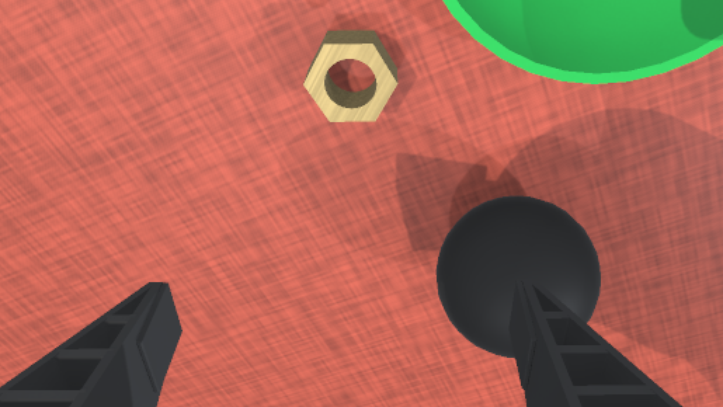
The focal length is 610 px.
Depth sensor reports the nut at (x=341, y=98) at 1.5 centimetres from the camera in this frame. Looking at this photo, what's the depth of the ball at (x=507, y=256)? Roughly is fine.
around 19 centimetres
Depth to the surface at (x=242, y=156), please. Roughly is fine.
around 22 centimetres
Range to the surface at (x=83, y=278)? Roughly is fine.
around 26 centimetres
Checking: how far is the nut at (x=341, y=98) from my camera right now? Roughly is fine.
That 1.5 centimetres doesn't fit this picture. I'd estimate 20 centimetres.
